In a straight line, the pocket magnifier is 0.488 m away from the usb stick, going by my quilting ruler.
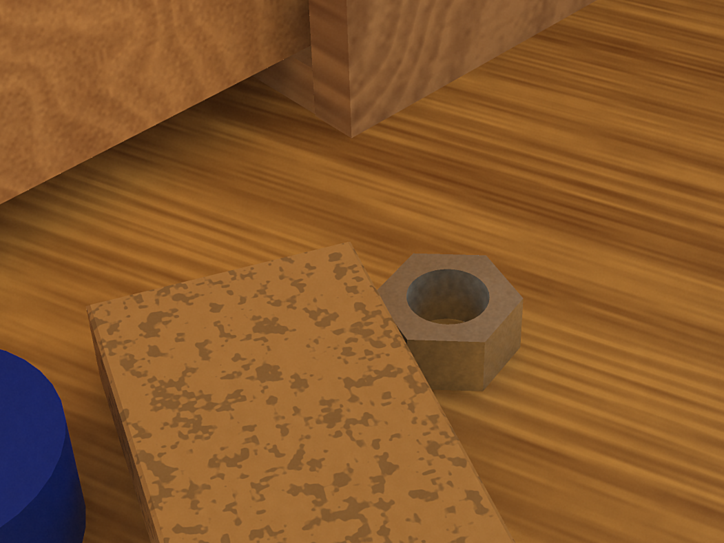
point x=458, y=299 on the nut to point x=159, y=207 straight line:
0.078 m
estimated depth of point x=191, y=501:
0.242 m
